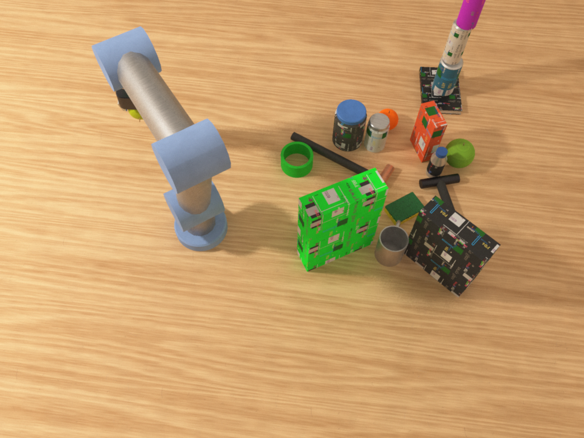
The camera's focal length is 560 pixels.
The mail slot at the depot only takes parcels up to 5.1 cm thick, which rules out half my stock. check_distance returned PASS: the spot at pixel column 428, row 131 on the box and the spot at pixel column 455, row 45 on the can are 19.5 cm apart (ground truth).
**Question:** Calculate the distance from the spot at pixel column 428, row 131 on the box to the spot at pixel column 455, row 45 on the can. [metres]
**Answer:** 0.195 m

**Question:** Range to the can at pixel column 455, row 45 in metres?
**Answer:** 1.174 m

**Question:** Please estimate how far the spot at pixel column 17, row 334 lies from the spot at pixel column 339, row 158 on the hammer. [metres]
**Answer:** 0.727 m

